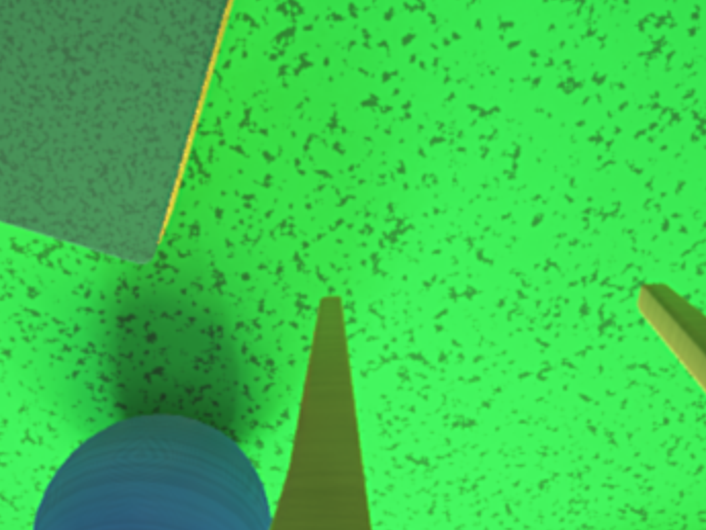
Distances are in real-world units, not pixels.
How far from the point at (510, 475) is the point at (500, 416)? 2.7 cm
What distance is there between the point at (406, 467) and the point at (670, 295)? 12.3 cm
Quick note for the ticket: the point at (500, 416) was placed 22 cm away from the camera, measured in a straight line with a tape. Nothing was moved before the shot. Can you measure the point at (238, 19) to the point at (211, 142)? 3 cm
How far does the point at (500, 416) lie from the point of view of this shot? 22 cm
